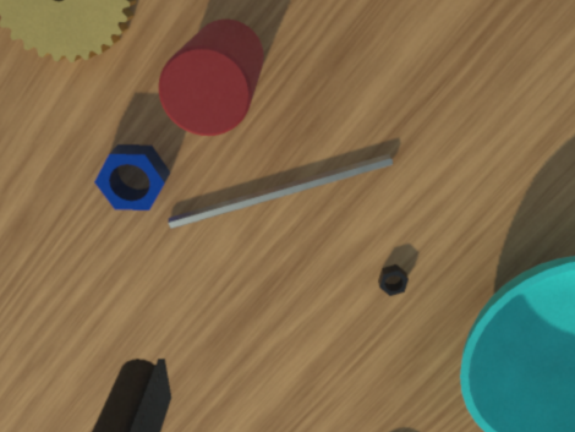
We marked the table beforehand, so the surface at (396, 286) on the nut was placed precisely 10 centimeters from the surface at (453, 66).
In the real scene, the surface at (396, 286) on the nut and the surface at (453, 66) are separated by 10 centimeters, point to point.
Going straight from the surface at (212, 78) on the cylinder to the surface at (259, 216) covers 9 centimeters.
